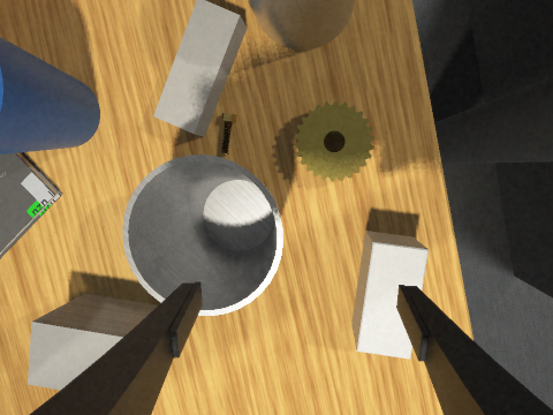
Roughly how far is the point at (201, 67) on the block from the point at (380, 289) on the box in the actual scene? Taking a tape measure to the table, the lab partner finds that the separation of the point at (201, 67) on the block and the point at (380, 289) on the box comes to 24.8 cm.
24.8 cm.
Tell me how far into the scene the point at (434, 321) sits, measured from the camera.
Approx. 17.1 cm.
